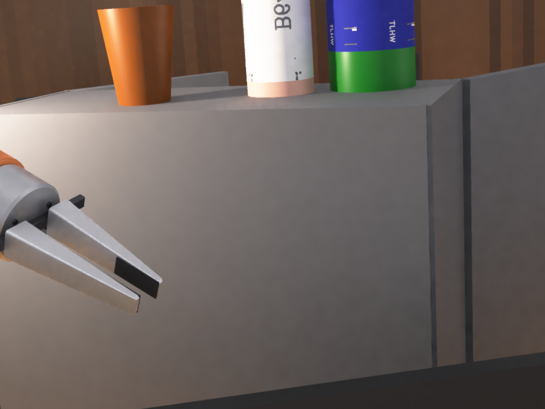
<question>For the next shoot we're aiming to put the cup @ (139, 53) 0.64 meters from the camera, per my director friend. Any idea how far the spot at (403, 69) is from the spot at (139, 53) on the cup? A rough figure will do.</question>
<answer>About 0.26 meters</answer>
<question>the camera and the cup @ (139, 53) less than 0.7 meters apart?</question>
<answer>No</answer>
